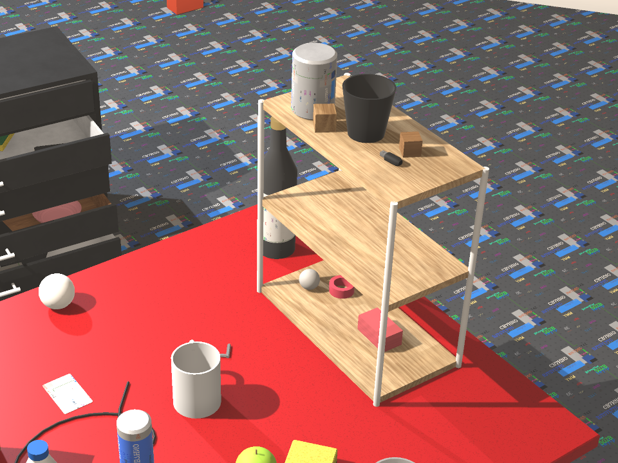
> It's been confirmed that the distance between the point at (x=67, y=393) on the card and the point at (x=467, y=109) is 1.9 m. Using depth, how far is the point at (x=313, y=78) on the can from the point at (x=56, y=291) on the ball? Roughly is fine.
0.5 m.
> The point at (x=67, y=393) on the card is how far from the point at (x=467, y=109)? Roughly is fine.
1.9 m.
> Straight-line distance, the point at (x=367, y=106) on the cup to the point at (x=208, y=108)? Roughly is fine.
1.8 m.
